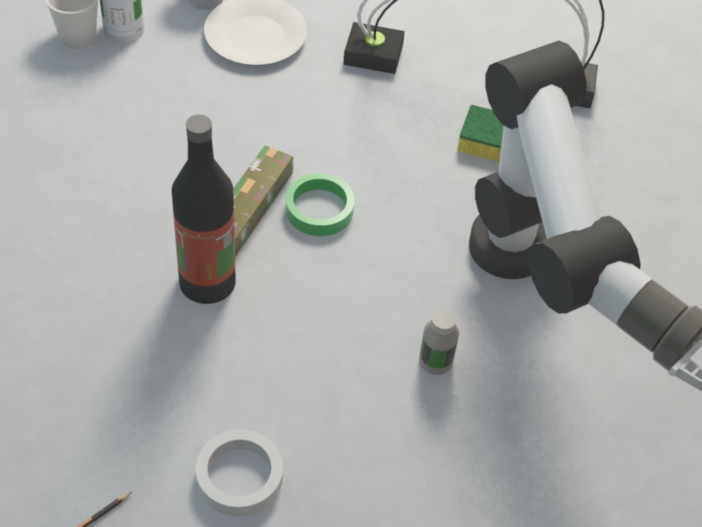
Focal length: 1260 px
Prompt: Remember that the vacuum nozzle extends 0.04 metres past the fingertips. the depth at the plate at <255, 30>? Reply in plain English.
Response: 2 metres or so.

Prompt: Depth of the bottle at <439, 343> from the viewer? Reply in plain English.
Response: About 1.57 metres.

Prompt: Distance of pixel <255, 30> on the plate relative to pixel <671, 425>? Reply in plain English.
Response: Roughly 0.9 metres.

